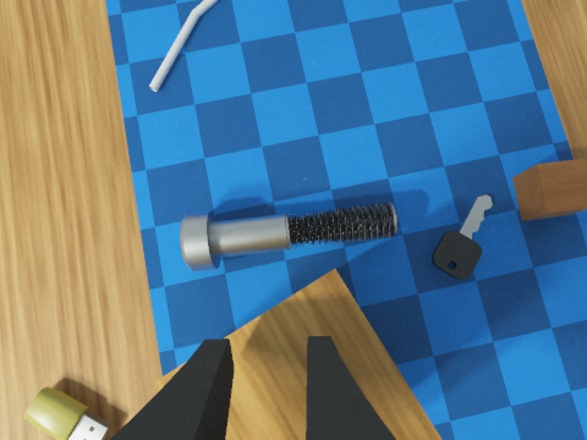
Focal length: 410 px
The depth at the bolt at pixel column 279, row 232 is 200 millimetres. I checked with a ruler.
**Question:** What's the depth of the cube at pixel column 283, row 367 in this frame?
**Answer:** 142 millimetres

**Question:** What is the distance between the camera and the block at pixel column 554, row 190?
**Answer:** 197 millimetres

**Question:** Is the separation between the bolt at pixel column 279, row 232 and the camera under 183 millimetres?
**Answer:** No

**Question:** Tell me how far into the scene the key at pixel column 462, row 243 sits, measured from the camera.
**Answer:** 216 millimetres

